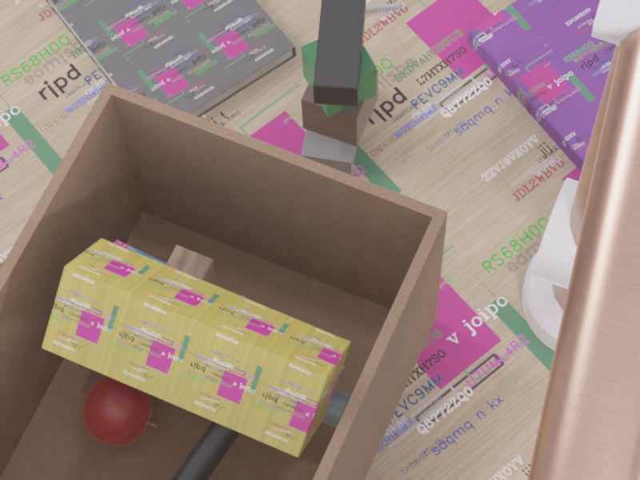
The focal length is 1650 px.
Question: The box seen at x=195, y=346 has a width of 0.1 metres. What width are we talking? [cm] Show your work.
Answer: Physical size = 10.0 cm (your figure)
So the width is 10.0 cm.
